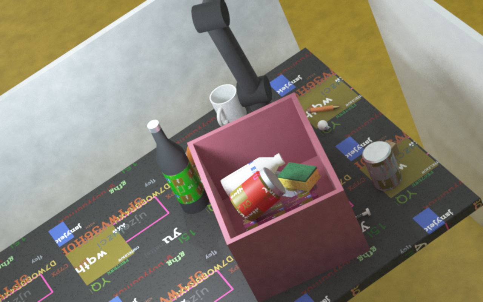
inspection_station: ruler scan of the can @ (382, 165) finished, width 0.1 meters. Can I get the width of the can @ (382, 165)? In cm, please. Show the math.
Real span ≈ 10.0 cm (given)
No estimate is needed, so the answer is 10.0 cm.
